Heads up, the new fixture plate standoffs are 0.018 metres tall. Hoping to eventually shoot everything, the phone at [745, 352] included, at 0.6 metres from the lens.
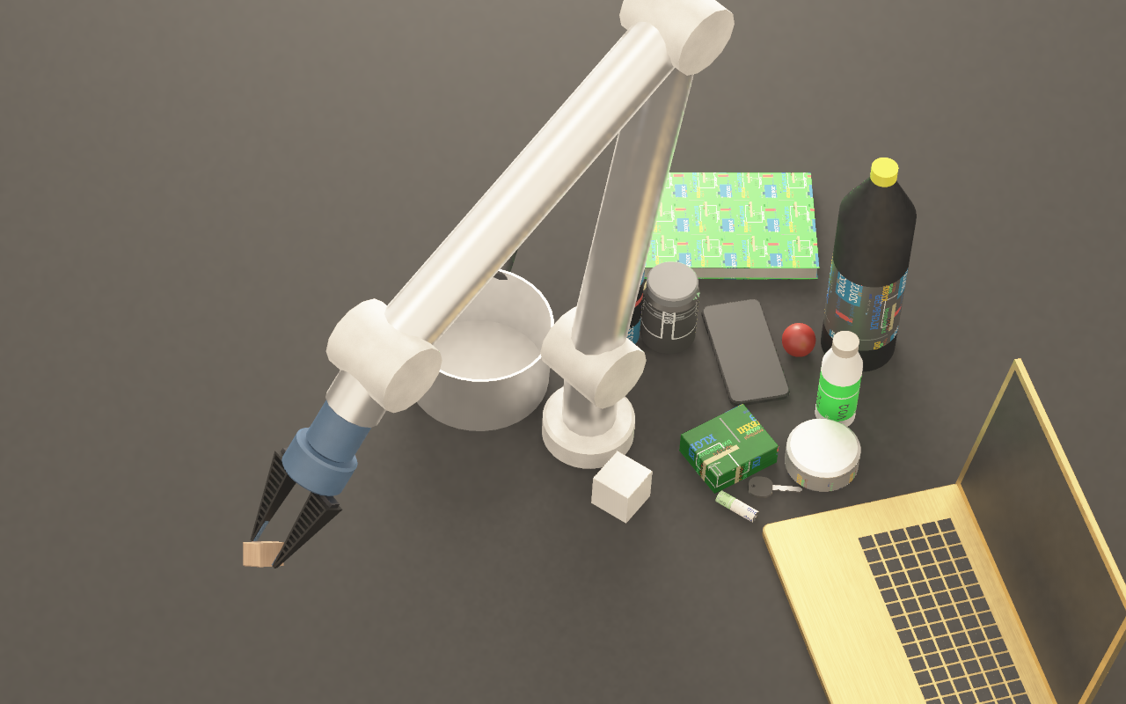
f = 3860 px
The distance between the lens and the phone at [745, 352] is 4.5 metres.
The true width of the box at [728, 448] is 0.1 metres.
